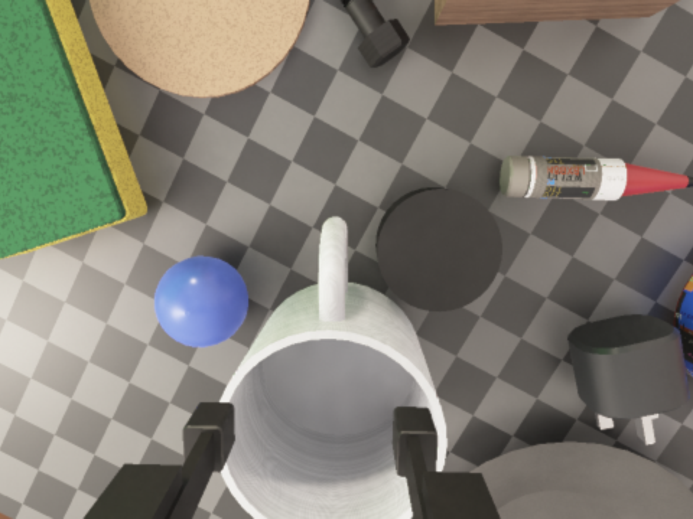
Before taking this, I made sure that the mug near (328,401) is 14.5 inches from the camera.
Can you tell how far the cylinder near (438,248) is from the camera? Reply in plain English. The cylinder near (438,248) sits 12.5 inches from the camera.
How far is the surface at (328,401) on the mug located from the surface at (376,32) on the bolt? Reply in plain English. Going straight from the surface at (328,401) on the mug to the surface at (376,32) on the bolt covers 9.7 inches.
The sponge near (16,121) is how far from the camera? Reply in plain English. The sponge near (16,121) sits 12 inches from the camera.
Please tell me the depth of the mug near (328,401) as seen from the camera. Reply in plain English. The mug near (328,401) is at a depth of 14.5 inches.
